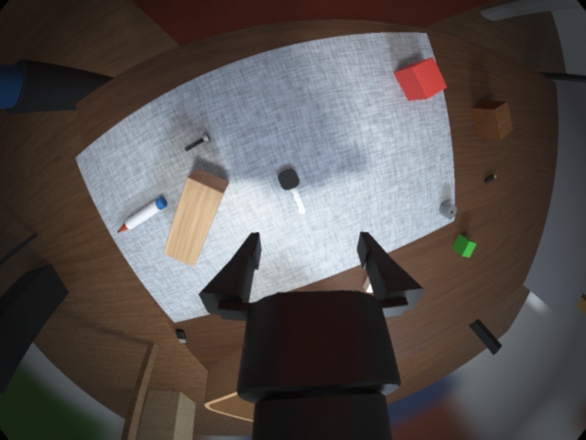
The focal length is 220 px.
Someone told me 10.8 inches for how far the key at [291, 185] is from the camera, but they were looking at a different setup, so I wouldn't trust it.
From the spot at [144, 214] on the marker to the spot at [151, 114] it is 4.5 inches.
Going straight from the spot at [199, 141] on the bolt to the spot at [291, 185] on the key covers 4.4 inches.
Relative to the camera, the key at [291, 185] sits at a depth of 9.6 inches.
